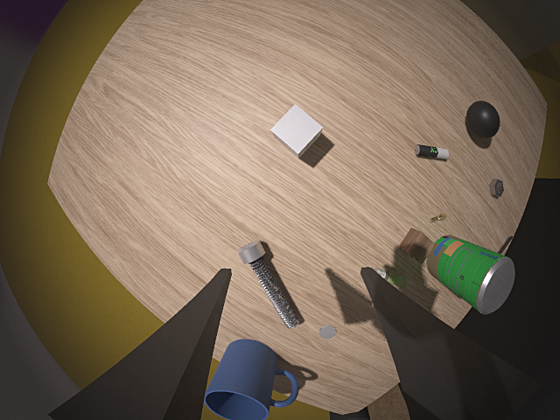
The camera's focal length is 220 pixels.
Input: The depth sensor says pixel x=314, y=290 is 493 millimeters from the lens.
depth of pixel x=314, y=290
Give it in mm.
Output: 493 millimeters
